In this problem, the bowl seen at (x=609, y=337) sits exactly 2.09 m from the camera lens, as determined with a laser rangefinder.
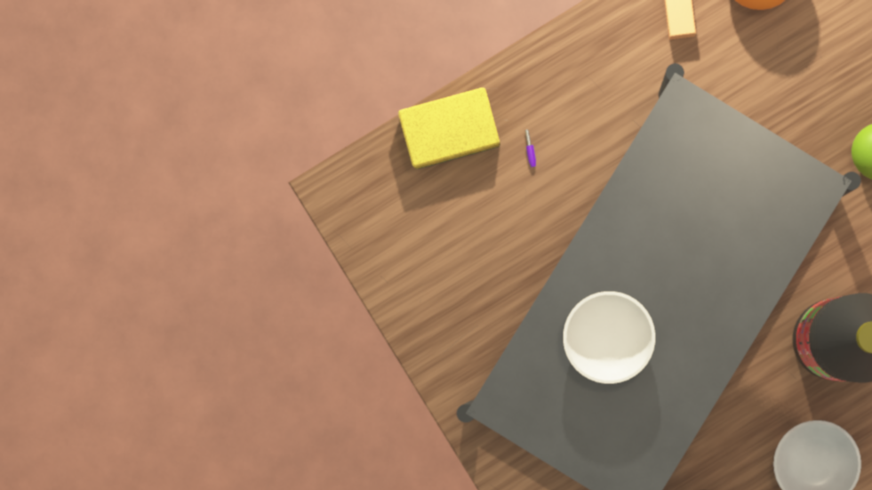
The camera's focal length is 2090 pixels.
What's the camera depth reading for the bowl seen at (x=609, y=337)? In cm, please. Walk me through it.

Depth ~ 209.0 cm (given)
There's nothing to calculate: the depth is 209.0 cm.
